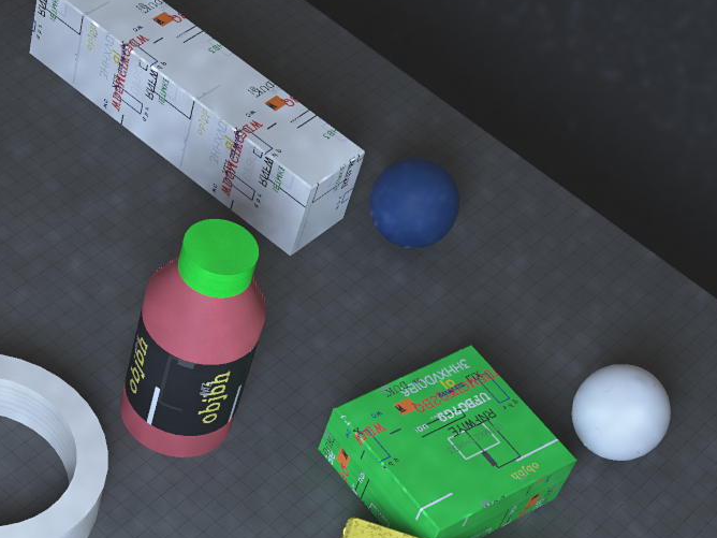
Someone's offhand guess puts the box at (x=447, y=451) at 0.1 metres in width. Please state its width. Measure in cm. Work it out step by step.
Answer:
Distance ≈ 78.9 cm
Opposite edges: (372, 513), (515, 393)
Span in the image = √((515 - 372)² + (513 - 393)²) = 187 px
Focal length ≈ 1840 px
True span = distance · span in the image / focal length = 78.9 · 187 / 1840 = 8.0 cm
